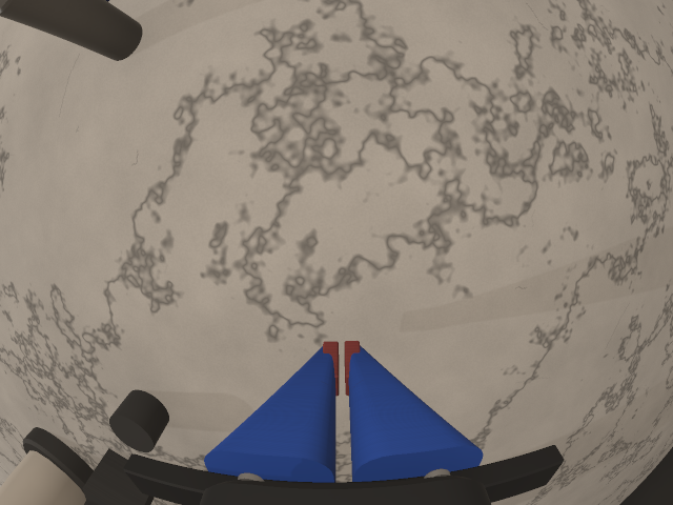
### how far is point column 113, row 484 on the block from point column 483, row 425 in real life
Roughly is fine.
23 cm

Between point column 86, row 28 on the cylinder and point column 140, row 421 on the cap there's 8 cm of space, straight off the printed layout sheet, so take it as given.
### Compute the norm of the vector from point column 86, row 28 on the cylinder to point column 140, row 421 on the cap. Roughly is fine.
8 cm

